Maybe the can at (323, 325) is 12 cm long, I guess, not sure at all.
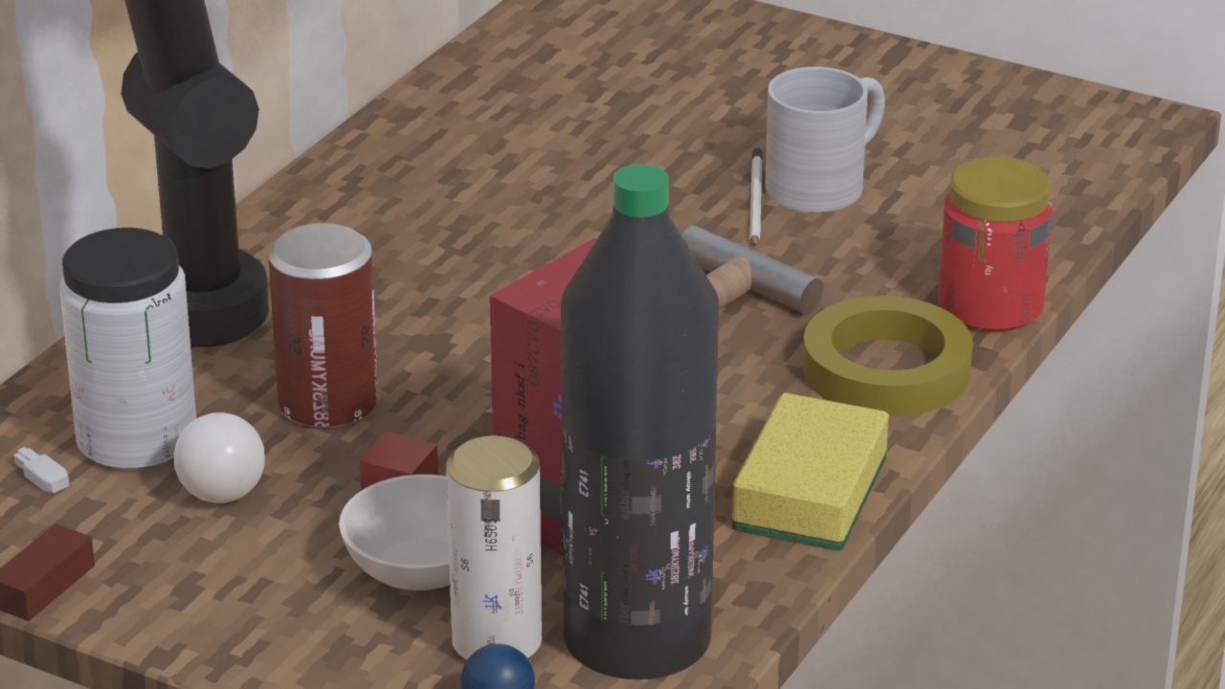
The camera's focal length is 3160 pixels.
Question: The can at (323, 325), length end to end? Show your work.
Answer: Distance from the camera ≈ 205.1 cm
Edge pixels: (318, 224), (327, 429)
Size in the image = sqrt((327 - 318)^2 + (429 - 224)^2) = 205 px
True size = distance from the camera * size in the image / focal length = 205.1 * 205 / 3160 = 13.3 cm
